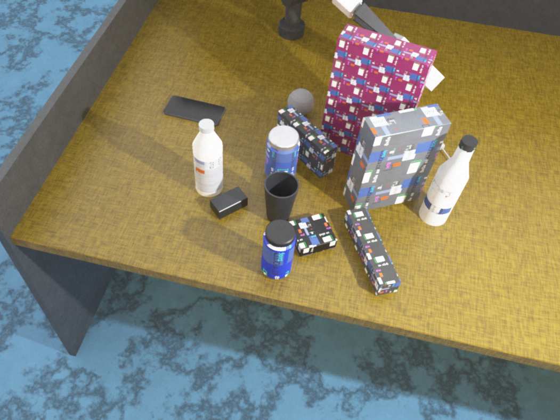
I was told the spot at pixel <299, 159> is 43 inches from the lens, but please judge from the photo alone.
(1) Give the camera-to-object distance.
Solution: 50.3 inches
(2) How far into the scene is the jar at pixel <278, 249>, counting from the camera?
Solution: 38.9 inches
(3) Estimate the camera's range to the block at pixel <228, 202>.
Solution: 45.3 inches
